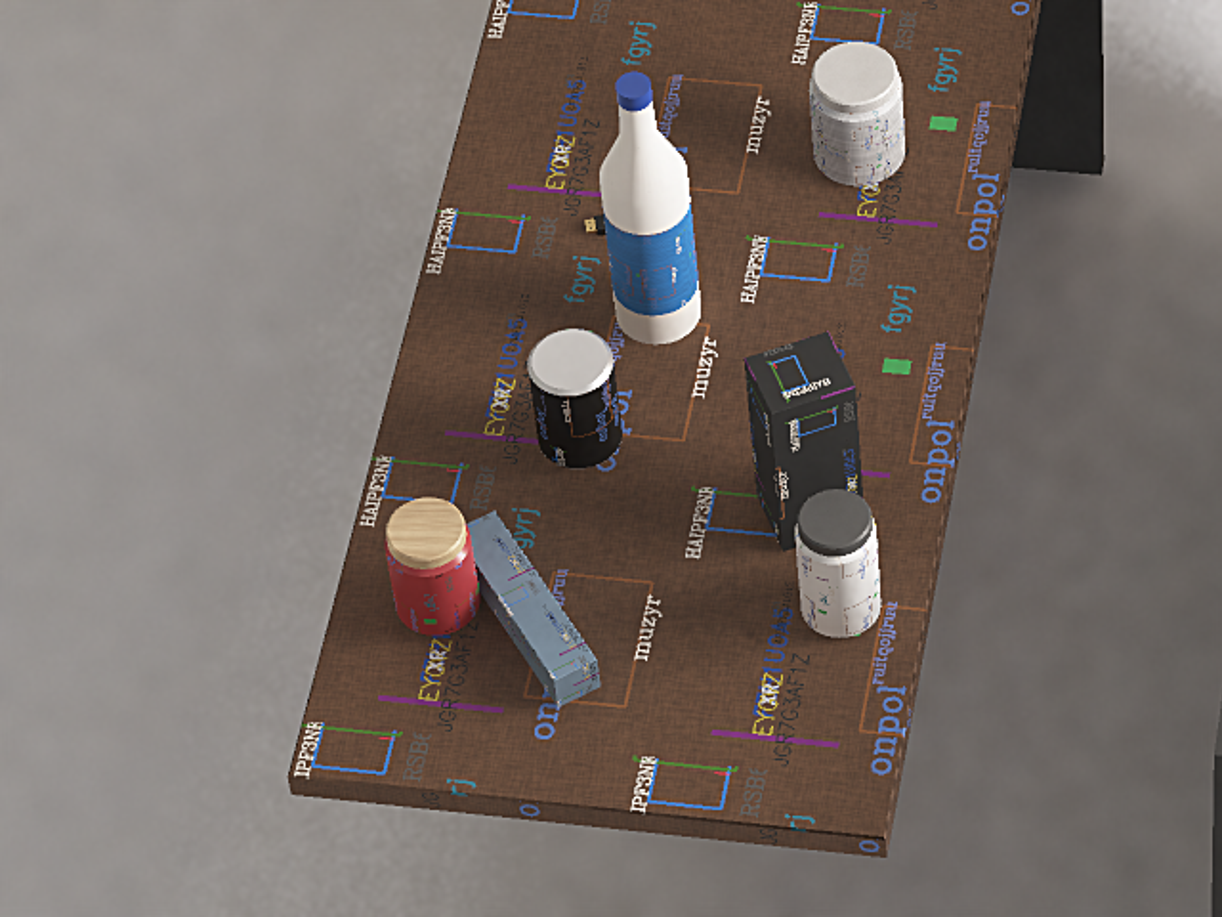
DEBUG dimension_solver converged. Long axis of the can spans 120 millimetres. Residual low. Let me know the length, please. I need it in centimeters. 12 cm
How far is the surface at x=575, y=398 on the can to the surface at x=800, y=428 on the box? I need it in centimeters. 21 cm
